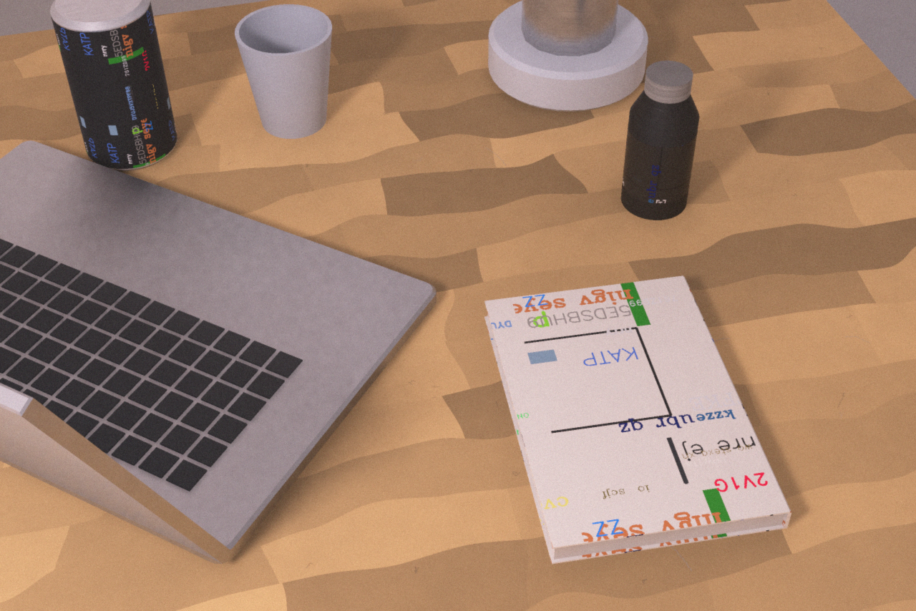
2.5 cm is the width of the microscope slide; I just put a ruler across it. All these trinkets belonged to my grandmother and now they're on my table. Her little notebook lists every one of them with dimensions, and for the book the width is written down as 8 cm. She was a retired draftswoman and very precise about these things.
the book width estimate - 8 cm
